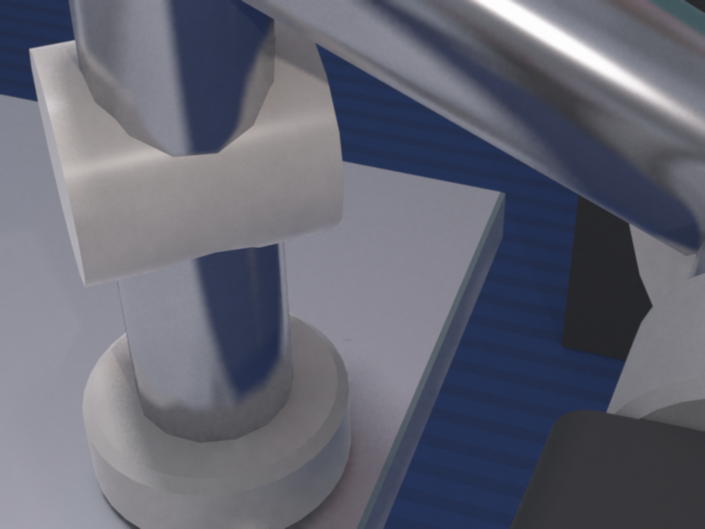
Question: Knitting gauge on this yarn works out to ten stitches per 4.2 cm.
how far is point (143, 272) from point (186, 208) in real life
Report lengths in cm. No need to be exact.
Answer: About 3 cm

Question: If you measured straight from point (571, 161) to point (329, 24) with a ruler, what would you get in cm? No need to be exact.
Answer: About 7 cm

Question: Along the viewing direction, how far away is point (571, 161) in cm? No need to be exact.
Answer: About 34 cm

